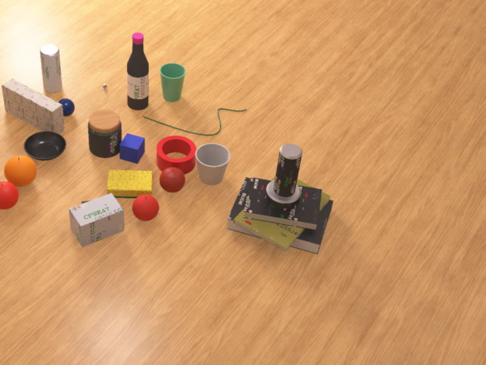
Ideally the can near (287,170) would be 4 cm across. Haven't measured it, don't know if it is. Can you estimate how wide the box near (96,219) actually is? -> 9 cm
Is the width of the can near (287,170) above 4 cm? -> Yes
